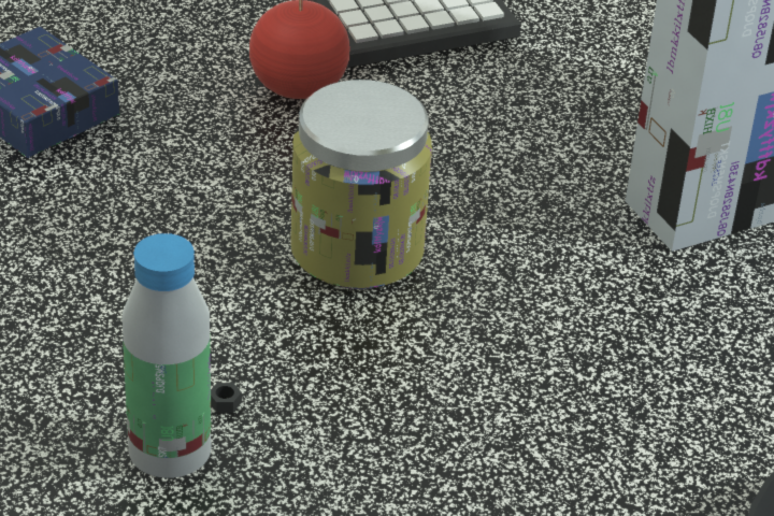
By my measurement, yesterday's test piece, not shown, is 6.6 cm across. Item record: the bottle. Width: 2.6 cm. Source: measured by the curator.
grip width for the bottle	2.6 cm
